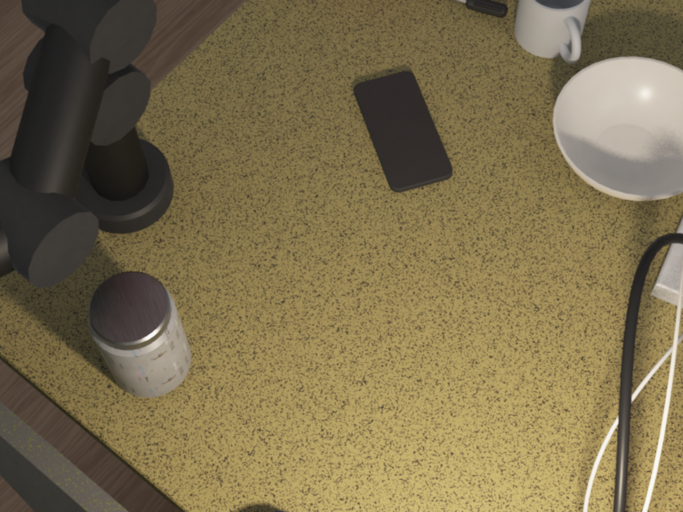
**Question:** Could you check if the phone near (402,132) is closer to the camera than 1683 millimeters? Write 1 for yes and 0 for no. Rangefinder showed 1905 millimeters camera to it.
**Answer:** 0

